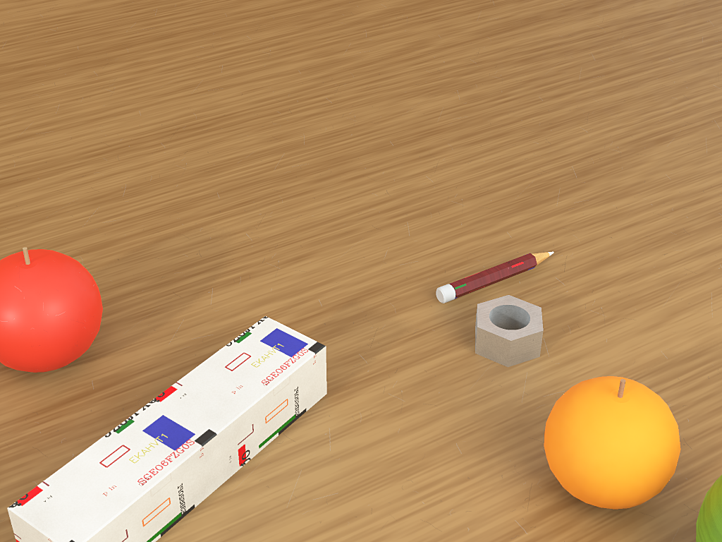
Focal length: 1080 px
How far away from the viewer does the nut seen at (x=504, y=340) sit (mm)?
630 mm
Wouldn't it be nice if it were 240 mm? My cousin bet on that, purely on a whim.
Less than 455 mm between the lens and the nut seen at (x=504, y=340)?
No
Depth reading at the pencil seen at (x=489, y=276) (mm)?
699 mm
